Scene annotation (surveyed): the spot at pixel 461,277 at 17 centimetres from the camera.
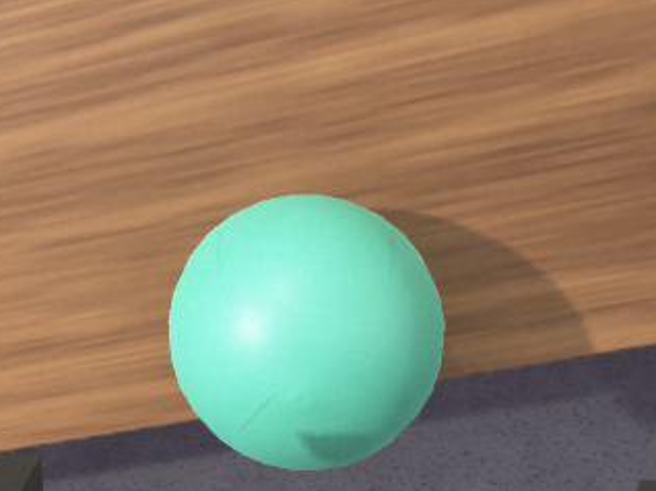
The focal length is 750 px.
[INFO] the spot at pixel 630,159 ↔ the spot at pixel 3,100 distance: 13.2 centimetres.
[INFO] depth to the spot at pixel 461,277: 17 centimetres.
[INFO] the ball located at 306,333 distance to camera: 11.8 centimetres.
